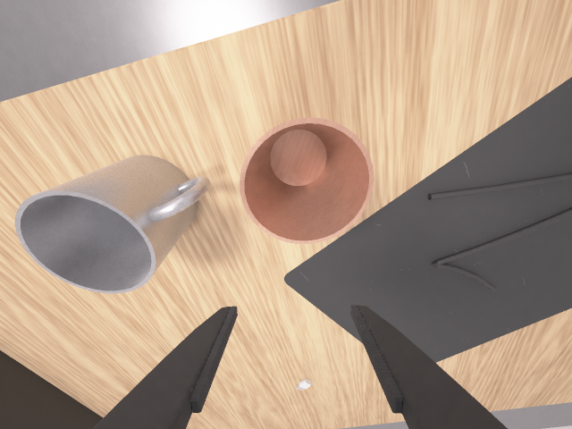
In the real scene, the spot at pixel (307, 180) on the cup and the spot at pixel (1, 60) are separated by 1539 millimeters, point to point.
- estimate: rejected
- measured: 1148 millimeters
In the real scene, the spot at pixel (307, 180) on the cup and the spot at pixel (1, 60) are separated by 1148 millimeters, point to point.
